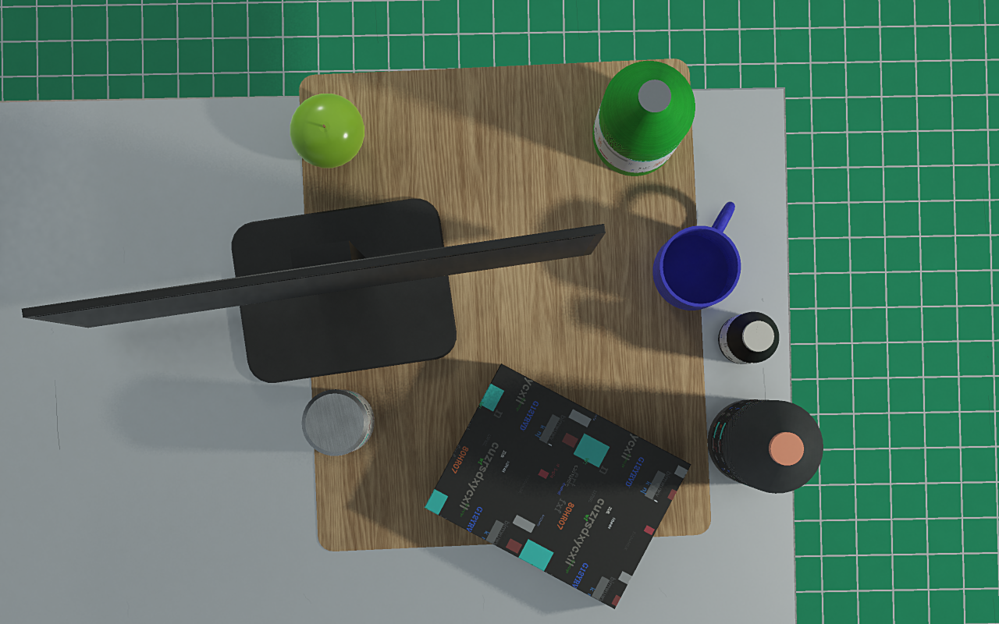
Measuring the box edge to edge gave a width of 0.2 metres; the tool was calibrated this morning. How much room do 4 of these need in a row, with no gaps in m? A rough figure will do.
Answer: That would be 0.8 metres.
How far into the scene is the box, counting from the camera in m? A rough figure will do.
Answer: The depth is 2.1 metres.
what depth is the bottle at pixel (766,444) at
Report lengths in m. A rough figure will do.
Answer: 1.9 metres from the camera.
